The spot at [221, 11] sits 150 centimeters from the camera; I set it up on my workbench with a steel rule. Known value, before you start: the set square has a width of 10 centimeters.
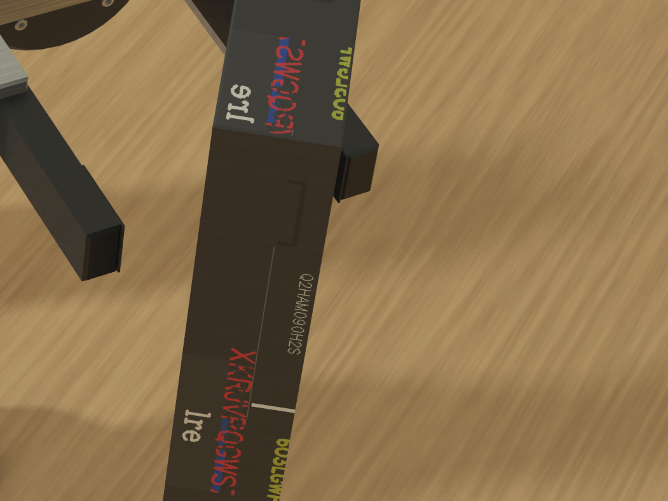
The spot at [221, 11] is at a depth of 150 centimeters.
